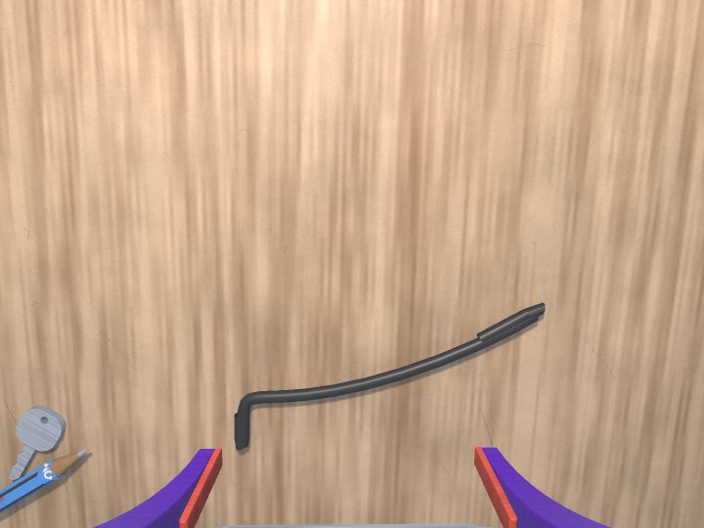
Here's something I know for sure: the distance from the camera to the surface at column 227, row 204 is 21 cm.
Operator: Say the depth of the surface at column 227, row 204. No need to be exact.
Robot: 21 cm
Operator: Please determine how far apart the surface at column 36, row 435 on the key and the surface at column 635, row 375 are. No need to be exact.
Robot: 31 cm
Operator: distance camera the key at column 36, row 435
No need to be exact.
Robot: 22 cm
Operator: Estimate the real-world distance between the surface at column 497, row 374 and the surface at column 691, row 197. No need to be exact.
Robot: 13 cm
